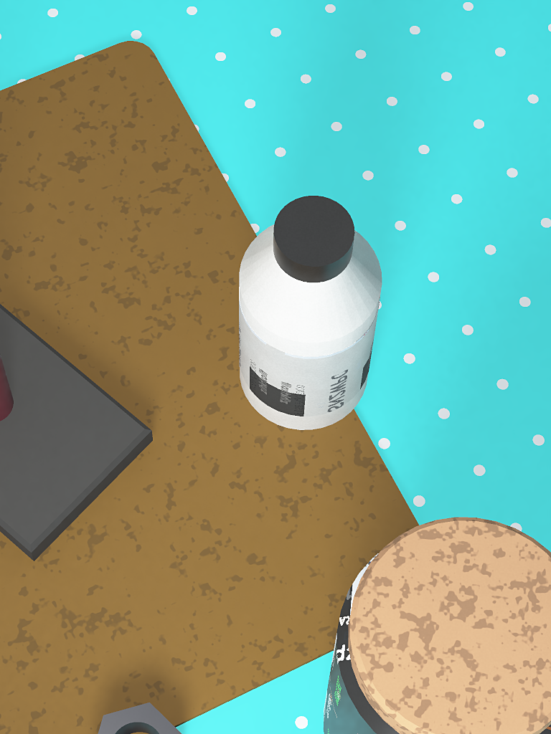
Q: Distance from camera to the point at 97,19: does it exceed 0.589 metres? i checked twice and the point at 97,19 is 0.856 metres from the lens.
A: yes
